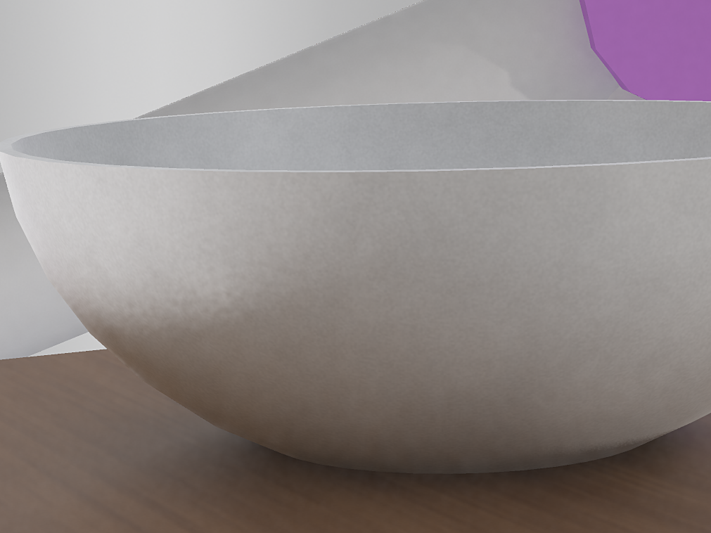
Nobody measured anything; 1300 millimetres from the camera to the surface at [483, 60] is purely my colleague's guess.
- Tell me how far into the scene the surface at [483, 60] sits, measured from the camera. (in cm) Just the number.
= 95.9
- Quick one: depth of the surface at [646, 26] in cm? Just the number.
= 94.1
